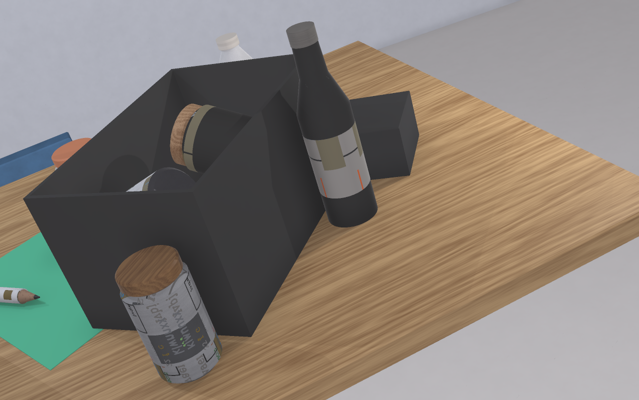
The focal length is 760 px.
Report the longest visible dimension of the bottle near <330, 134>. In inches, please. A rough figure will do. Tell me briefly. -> Along its longest axis, the bottle near <330, 134> measures 9 in.
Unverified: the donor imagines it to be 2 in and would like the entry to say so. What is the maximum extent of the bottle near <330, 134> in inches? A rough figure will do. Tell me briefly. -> The span of the bottle near <330, 134> along its longest direction is 9 in.
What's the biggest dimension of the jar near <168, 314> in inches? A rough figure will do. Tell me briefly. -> The true length of the jar near <168, 314>, not its pixel size, is 5 in.
